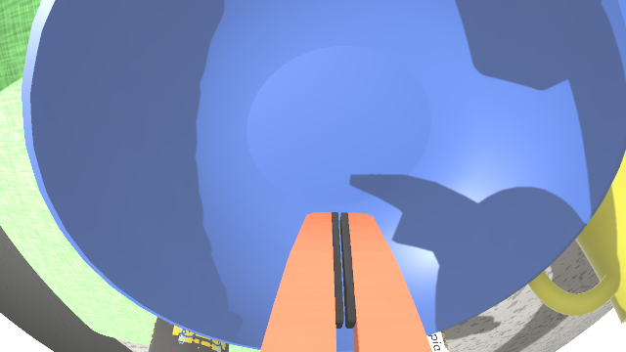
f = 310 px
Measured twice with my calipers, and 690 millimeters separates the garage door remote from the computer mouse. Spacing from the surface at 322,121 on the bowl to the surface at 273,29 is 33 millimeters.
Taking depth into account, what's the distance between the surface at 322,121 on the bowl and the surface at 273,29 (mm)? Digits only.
33

